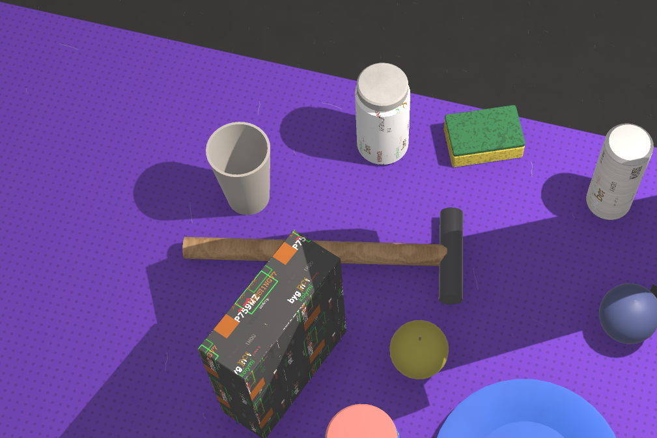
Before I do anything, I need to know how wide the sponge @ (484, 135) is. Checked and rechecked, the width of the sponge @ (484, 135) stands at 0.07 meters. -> 0.07 meters.
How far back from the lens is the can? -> 1.37 meters.
